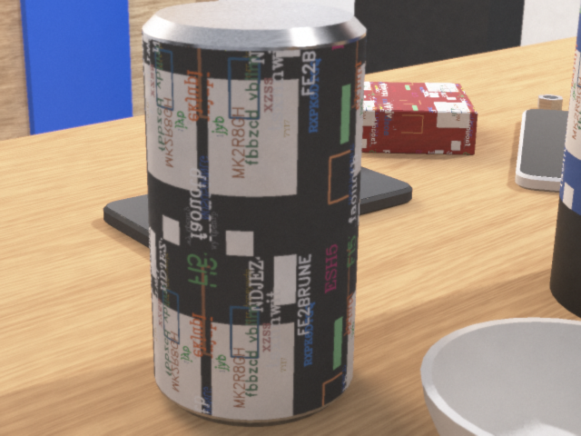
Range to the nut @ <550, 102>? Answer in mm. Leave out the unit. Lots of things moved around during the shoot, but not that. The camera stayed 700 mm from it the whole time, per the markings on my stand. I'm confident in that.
700
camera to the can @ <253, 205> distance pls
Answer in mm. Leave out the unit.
280
